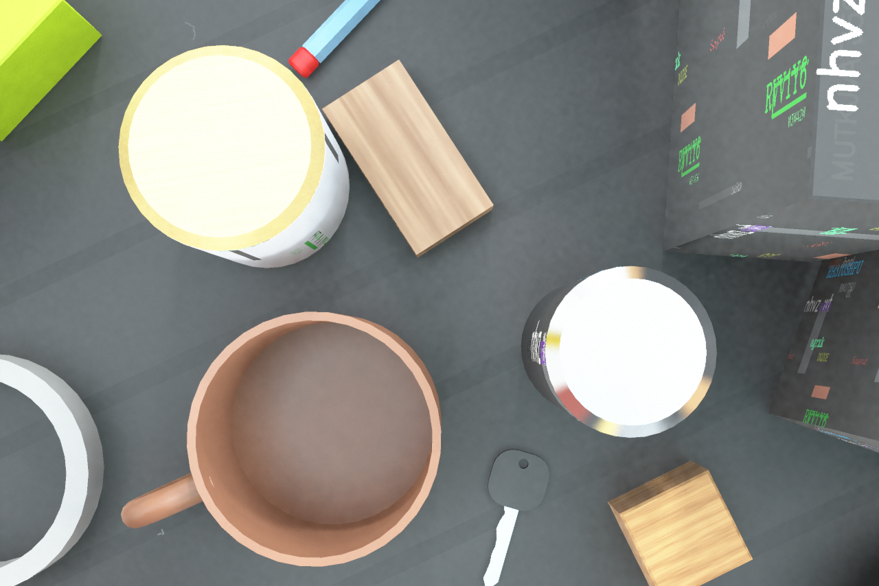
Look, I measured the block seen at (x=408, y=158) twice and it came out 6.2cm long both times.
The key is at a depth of 48.3cm.
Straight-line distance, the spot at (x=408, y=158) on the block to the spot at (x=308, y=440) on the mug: 10.8cm.
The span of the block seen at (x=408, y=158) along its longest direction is 6.2cm.
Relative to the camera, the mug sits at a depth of 48.4cm.
